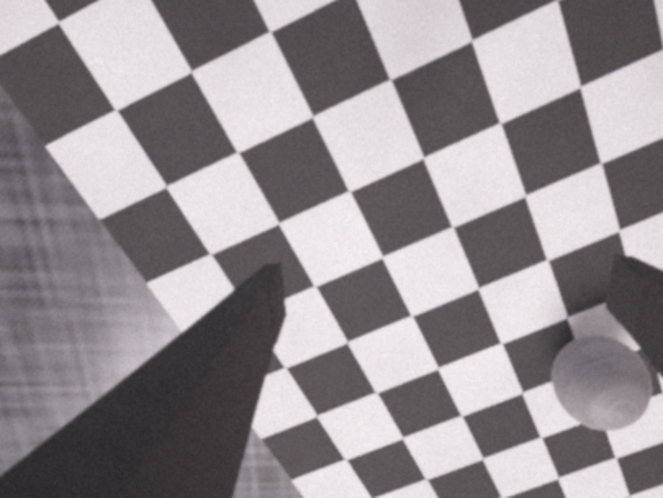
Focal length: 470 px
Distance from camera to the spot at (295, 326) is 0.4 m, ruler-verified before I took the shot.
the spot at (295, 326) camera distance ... 0.4 m
